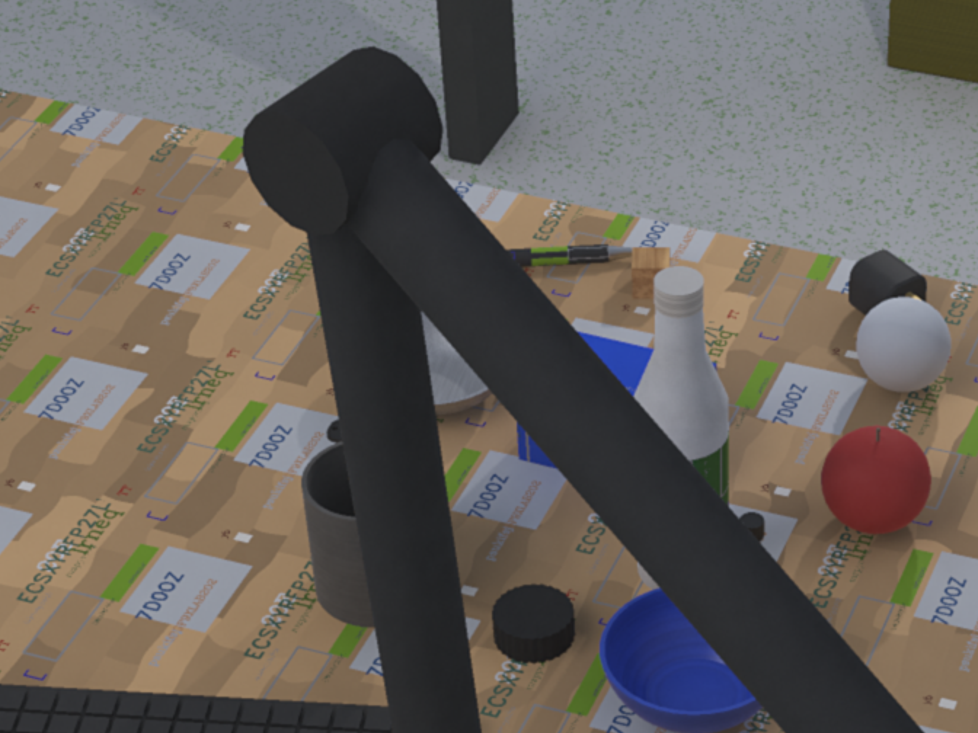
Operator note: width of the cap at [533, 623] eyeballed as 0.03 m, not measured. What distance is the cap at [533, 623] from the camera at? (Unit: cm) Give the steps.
Actual size ≈ 5.1 cm
Opposite edges: (492, 623), (574, 623)
Size in pixels = 574 − 492 = 82 px
Focal length ≈ 2780 px
Distance = focal length × actual size / size in pixels = 2780 × 5.1 / 82 = 172.9 cm
